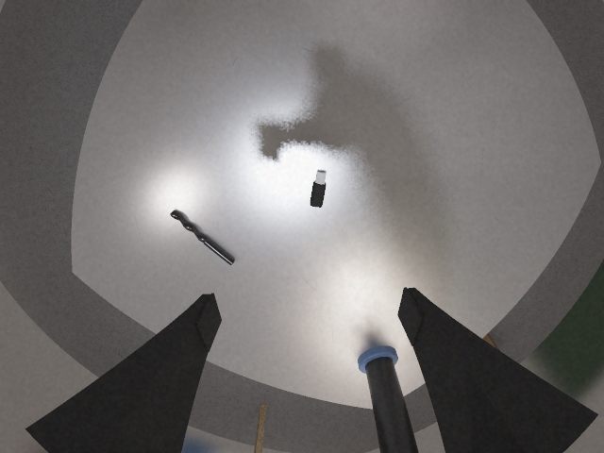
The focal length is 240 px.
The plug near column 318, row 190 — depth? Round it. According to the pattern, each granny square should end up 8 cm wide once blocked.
30 cm
